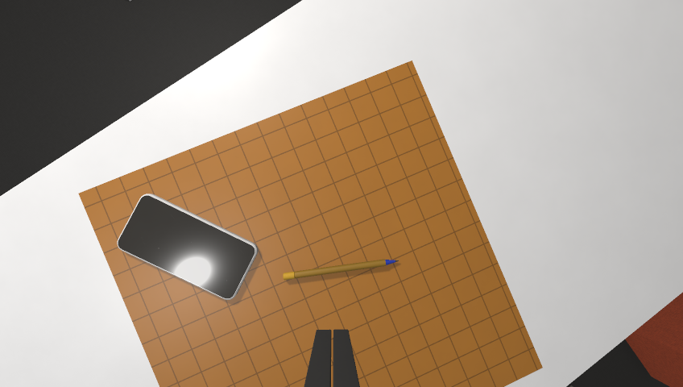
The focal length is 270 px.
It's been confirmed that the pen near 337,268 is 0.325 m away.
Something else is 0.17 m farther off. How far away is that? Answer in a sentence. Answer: Going by the figure you gave, it's 0.495 m.
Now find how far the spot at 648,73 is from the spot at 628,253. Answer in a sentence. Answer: Going straight from the spot at 628,253 to the spot at 648,73 covers 0.239 m.
